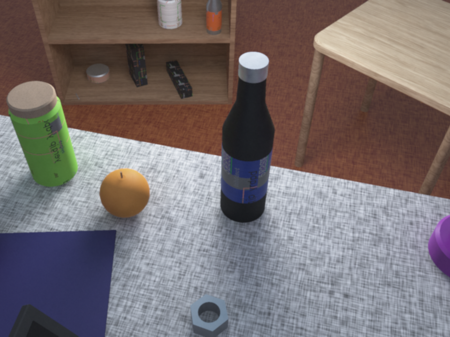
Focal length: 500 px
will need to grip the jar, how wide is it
~62 mm
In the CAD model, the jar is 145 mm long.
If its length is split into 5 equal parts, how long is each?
29 mm
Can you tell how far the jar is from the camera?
~621 mm
